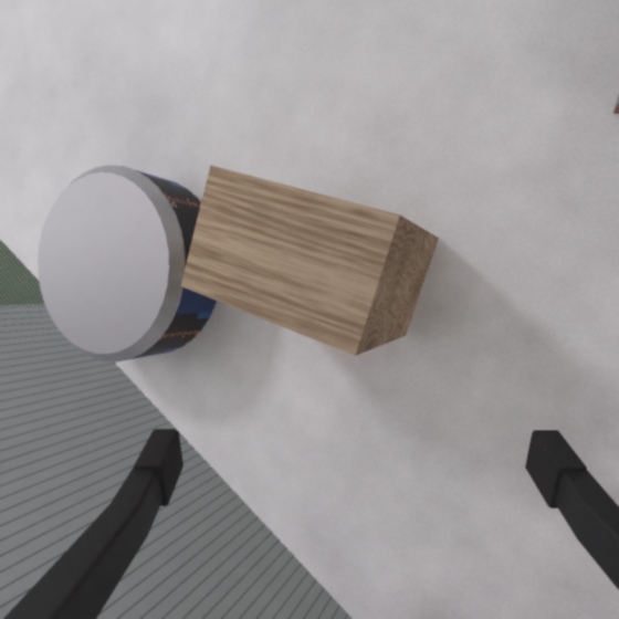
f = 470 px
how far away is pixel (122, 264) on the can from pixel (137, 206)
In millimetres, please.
25
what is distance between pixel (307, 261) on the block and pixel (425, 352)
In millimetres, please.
71
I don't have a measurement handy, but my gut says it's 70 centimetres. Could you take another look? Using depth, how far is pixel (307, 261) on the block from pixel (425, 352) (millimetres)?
71
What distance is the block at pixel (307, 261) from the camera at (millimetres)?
131
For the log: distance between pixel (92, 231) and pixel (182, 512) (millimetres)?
512
